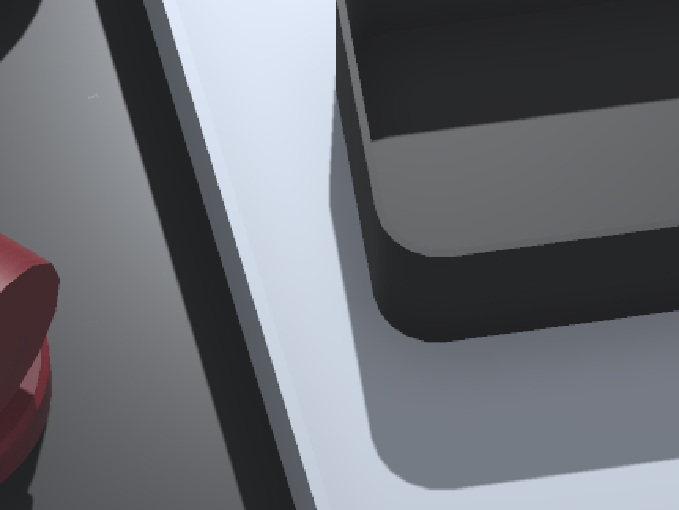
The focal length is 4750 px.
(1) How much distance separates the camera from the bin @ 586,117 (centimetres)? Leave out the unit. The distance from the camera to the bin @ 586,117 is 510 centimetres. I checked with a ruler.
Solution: 510
